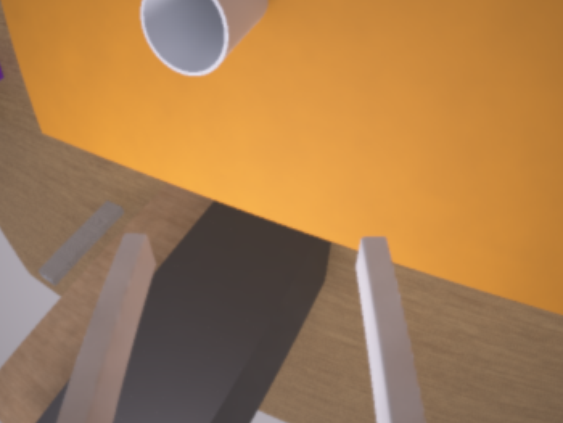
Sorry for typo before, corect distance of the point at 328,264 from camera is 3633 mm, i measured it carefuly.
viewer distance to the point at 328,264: 3633 mm.
